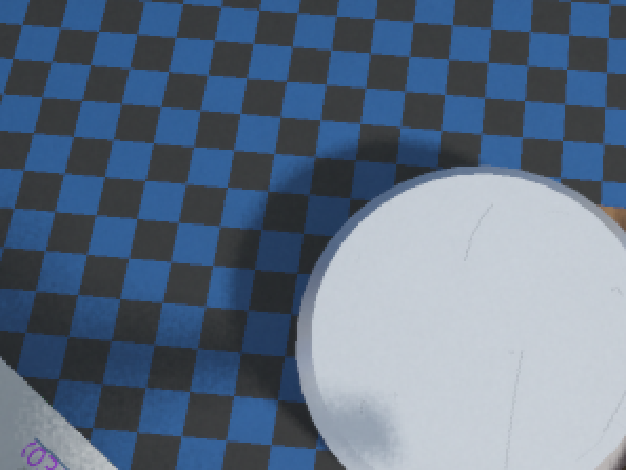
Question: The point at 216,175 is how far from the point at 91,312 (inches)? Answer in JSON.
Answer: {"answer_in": 2}

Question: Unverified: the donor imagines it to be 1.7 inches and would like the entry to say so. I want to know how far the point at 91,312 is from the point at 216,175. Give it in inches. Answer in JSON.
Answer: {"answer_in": 2}

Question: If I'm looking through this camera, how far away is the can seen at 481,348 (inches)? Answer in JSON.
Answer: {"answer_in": 7.3}

